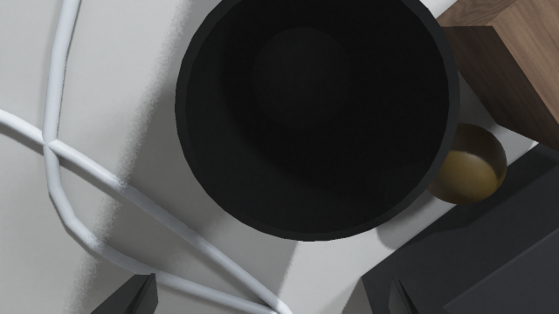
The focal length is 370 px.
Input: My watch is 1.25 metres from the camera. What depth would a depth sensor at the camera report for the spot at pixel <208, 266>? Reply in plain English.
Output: It's roughly 0.22 metres from the lens.
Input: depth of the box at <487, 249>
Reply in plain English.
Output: Close to 0.17 metres.
